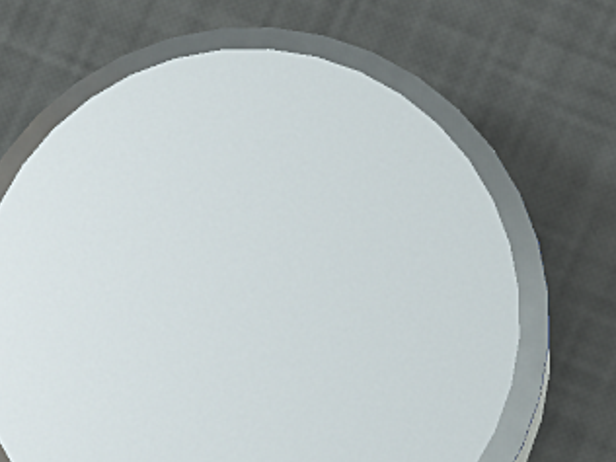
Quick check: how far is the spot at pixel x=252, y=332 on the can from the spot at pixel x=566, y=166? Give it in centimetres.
6.4 cm
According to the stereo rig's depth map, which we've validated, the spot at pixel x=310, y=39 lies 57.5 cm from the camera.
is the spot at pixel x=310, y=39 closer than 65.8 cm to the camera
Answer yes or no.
yes
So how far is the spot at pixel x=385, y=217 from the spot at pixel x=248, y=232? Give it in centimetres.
1.9 cm
